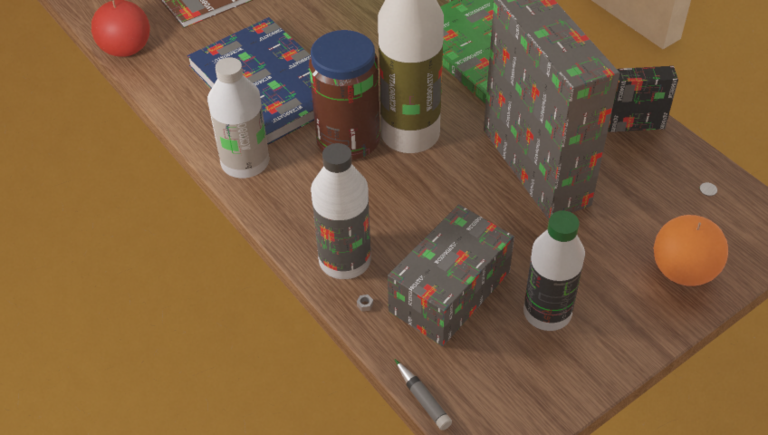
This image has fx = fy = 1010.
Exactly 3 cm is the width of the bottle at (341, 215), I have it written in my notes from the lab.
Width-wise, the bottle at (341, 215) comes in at 3 cm.
